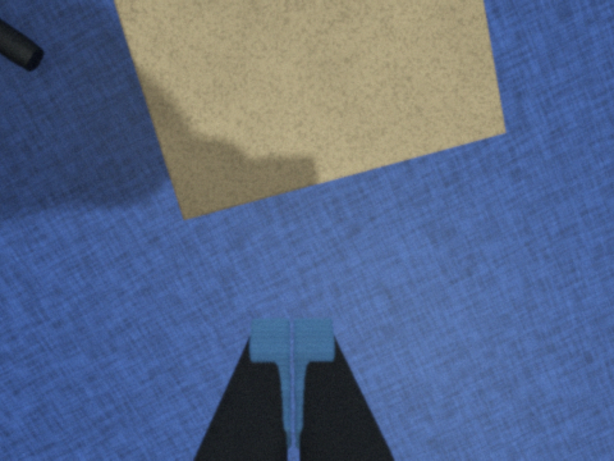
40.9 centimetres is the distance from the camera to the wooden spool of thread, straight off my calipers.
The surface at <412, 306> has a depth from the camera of 22.5 centimetres.
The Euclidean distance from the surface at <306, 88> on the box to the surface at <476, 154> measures 10.1 centimetres.
